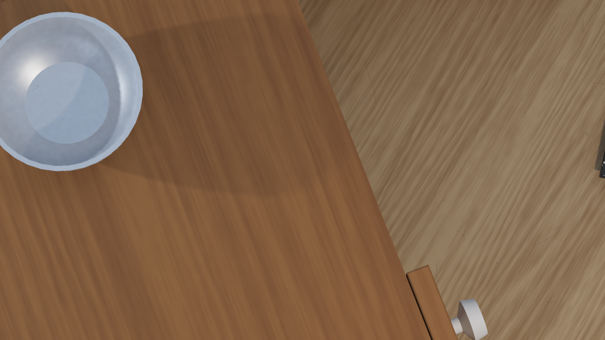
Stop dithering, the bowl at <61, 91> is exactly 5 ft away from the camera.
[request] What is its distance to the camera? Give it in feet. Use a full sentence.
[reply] Relative to the camera, the bowl at <61, 91> sits at a depth of 5 ft.
